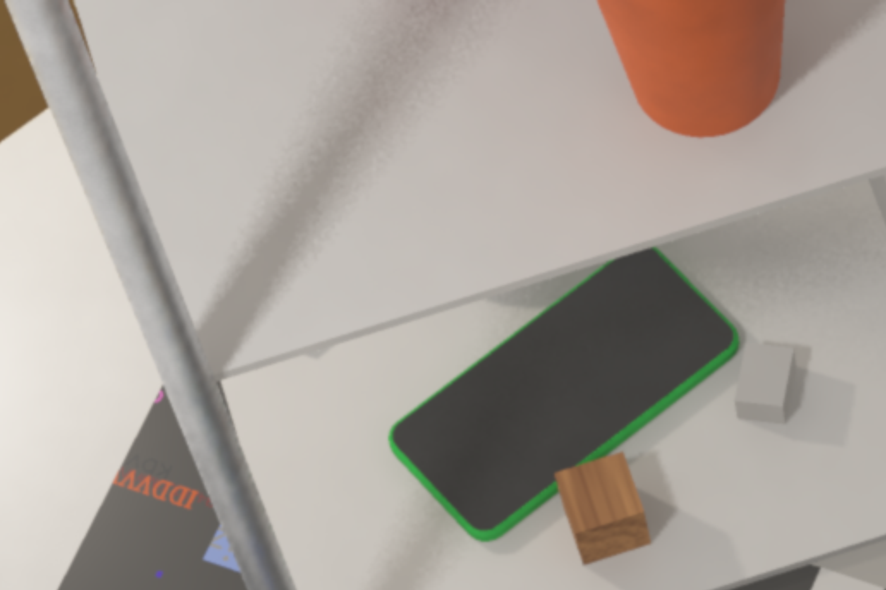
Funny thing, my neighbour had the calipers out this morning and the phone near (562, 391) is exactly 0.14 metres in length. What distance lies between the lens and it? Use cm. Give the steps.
Actual span ~ 14.0 cm (your figure)
Endpoints: (430, 493), (697, 288)
Span in the image = sqrt((697 - 430)**2 + (493 - 288)**2) = 337 px
Focal length ~ 4470 px
Distance = focal length * actual span / span in the image = 4470 * 14.0 / 337 = 185.7 cm
